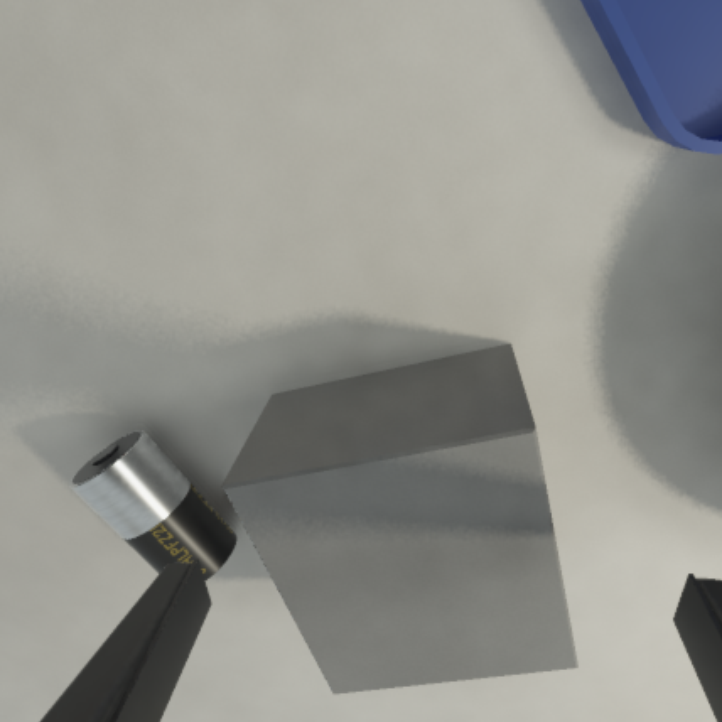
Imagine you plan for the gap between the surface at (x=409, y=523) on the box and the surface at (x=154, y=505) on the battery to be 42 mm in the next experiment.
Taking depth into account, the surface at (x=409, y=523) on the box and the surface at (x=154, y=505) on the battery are 85 mm apart.
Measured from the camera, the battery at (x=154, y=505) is 168 mm away.
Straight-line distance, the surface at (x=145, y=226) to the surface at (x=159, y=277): 14 mm.
